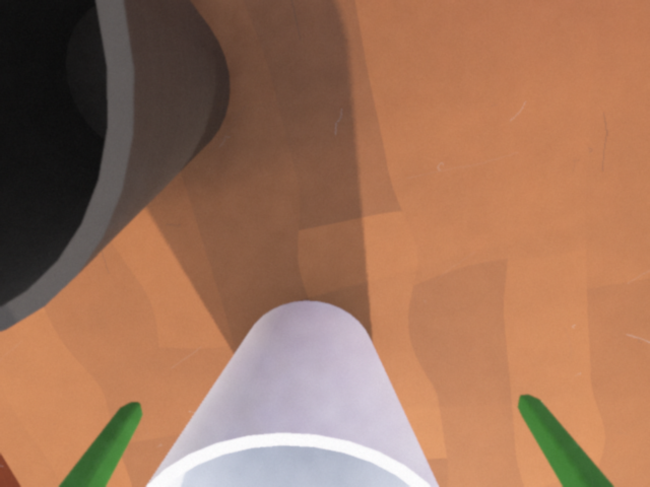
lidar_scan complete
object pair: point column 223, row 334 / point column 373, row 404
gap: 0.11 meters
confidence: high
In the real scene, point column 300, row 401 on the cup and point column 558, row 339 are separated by 0.16 meters, point to point.
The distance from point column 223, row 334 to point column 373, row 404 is 0.11 meters.
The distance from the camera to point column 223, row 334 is 0.22 meters.
